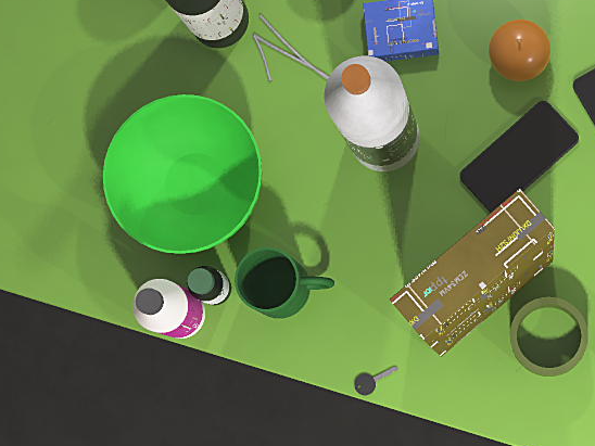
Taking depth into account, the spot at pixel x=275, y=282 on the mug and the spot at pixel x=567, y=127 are 0.41 m apart.
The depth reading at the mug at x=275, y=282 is 1.94 m.
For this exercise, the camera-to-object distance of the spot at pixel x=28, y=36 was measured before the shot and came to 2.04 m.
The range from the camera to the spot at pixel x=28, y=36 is 2.04 m.
